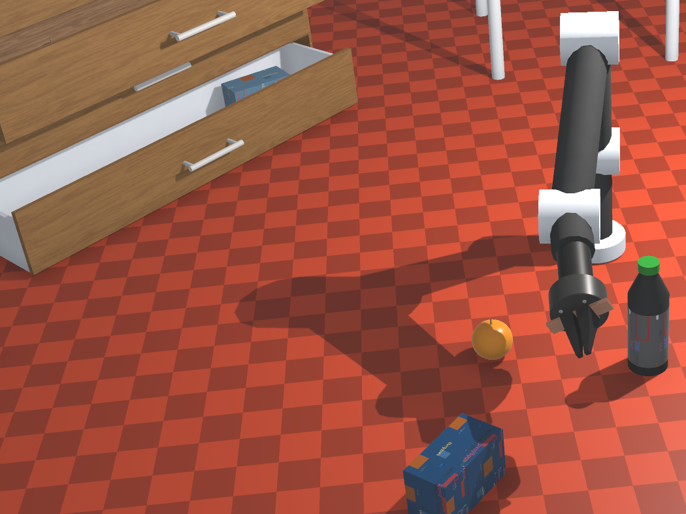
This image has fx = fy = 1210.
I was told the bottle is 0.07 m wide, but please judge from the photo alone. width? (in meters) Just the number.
0.06

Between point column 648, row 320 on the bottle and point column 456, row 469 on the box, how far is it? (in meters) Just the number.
0.37

